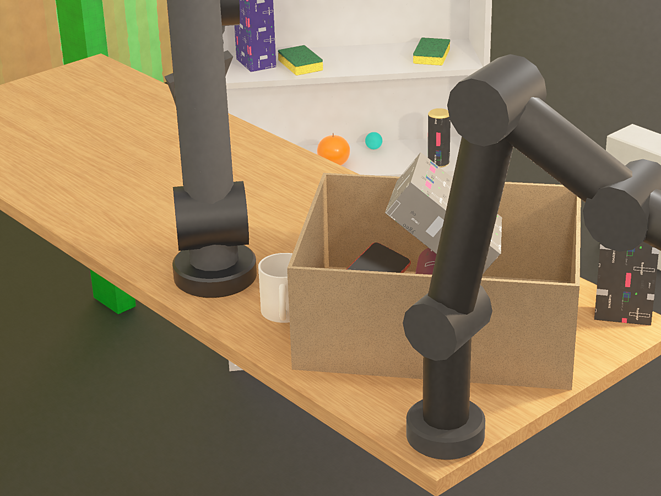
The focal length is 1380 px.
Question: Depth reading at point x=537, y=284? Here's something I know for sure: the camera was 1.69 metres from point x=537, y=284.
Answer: 1.69 metres

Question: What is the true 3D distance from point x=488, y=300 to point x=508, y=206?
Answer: roughly 0.38 metres

